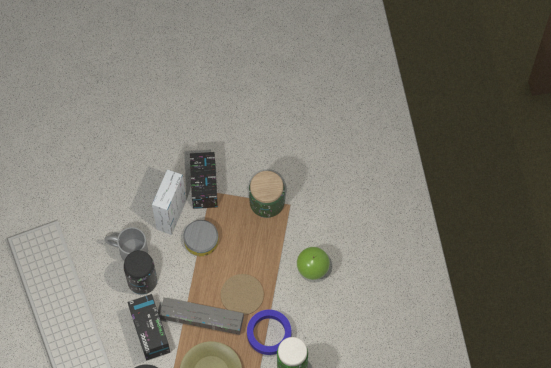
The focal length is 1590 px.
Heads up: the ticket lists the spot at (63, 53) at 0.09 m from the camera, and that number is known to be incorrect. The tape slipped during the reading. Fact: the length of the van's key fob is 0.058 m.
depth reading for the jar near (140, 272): 3.74 m
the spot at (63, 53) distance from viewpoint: 4.1 m
